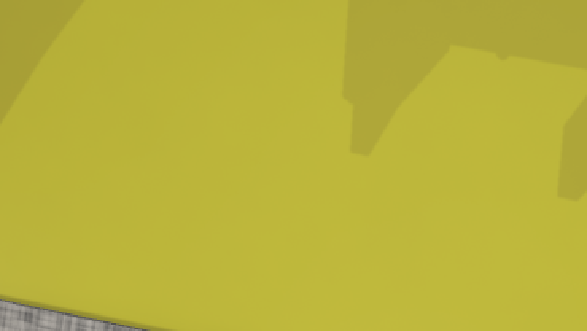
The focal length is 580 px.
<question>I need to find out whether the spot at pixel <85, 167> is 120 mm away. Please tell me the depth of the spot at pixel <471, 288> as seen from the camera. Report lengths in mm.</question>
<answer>233</answer>
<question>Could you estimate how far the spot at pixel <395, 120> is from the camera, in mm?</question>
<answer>249</answer>
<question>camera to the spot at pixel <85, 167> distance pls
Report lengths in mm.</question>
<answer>294</answer>
